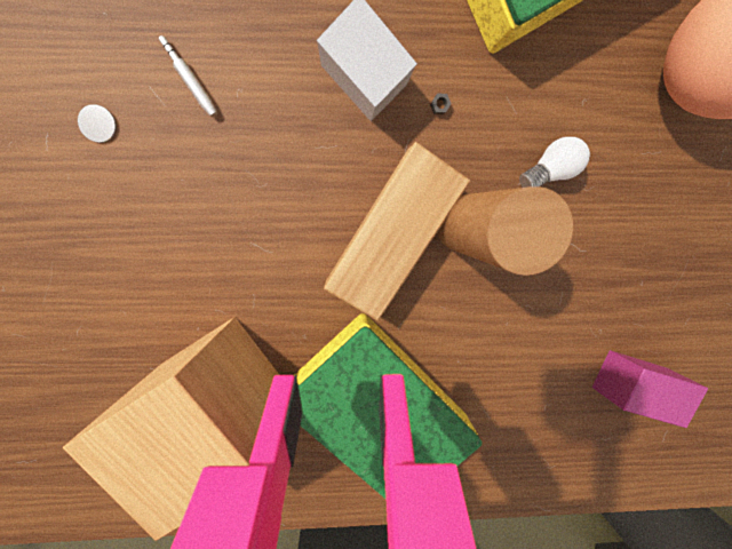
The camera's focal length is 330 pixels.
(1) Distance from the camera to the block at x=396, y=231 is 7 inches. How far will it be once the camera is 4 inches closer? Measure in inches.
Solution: 3
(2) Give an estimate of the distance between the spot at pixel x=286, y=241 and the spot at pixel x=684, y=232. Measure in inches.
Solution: 10.1
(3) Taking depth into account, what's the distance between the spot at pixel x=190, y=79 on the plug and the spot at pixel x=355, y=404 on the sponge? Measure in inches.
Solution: 7.8
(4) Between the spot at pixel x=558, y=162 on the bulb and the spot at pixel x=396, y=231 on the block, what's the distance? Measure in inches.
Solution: 3.8
